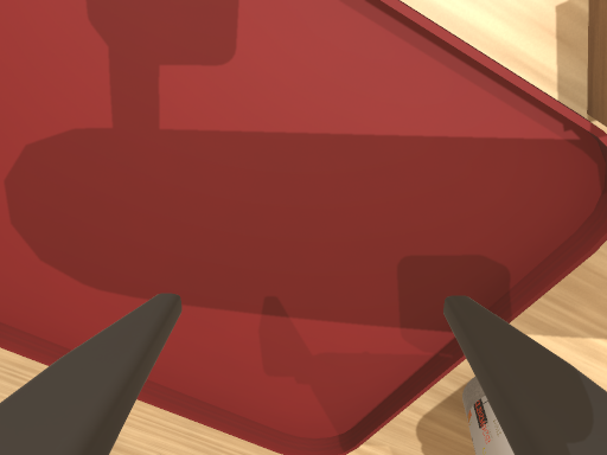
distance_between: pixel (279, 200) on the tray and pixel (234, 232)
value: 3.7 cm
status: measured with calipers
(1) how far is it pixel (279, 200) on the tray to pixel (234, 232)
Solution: 3.7 cm
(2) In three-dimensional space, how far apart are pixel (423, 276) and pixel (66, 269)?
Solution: about 23.6 cm
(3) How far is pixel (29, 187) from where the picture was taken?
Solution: about 24.8 cm
